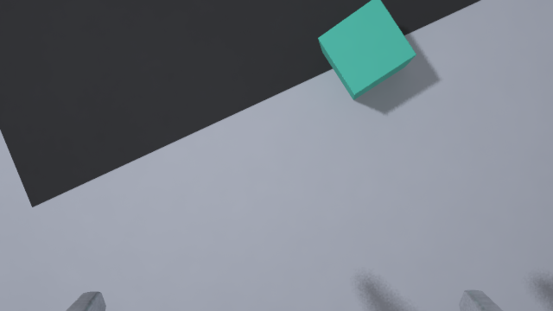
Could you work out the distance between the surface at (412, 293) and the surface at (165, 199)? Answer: 19.2 centimeters
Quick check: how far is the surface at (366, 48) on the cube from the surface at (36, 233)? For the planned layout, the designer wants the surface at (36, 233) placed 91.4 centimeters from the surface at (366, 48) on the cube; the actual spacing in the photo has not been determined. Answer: 30.4 centimeters
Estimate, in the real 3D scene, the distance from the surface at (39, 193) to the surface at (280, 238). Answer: 20.9 centimeters
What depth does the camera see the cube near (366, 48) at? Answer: 19 centimeters
